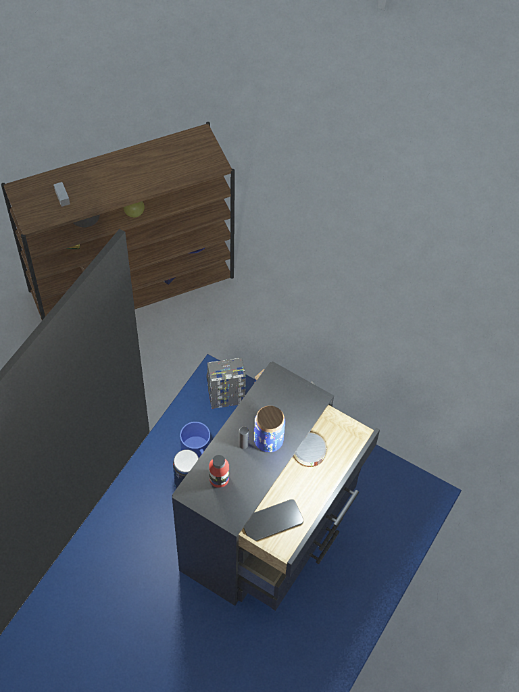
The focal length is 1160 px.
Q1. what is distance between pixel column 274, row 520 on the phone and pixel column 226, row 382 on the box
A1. My estimate is 61 centimeters.

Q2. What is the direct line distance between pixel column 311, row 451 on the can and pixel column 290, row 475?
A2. Close to 8 centimeters.

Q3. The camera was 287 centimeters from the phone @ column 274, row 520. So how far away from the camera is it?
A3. 287 centimeters, going by the figure you gave.

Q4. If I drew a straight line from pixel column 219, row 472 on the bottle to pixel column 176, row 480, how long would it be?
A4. It comes to 57 centimeters.

